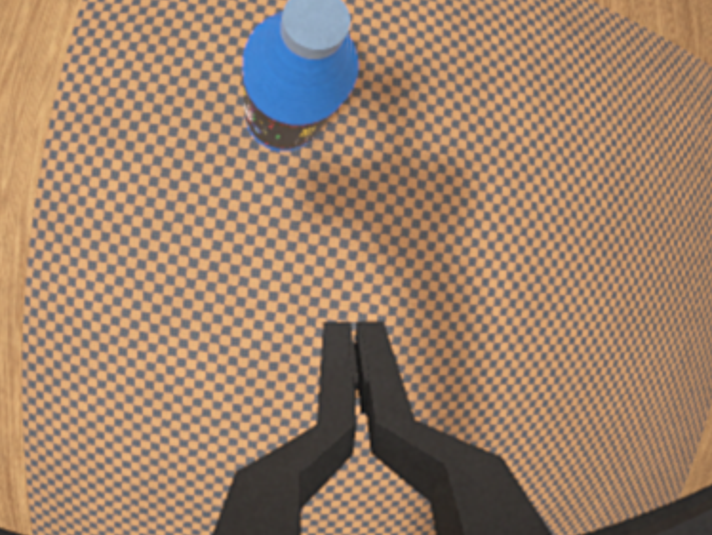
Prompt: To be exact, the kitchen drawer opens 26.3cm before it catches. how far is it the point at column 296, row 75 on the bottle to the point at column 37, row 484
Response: 45cm.

